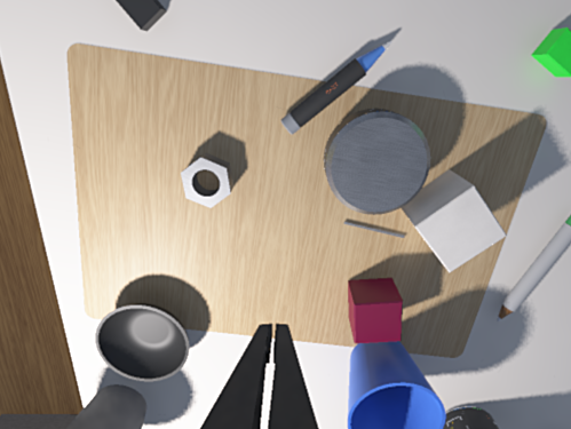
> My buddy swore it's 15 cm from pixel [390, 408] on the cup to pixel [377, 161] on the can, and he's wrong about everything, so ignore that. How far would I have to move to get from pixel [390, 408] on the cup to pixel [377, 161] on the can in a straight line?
26.1 cm
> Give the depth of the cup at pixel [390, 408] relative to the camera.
39.7 cm
